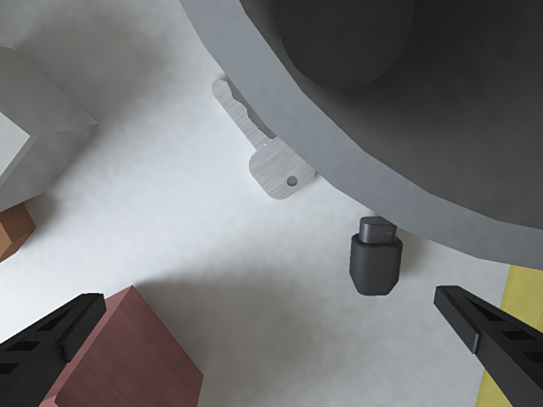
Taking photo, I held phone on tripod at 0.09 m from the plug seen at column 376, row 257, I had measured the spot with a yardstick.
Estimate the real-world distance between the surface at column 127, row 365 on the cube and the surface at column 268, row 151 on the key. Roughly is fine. I get 0.07 m.
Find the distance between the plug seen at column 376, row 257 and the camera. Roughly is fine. 0.09 m, as you mentioned.
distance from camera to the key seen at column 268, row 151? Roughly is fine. The camera is 0.09 m from the key seen at column 268, row 151.
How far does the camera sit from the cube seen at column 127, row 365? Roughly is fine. That's 0.08 m.
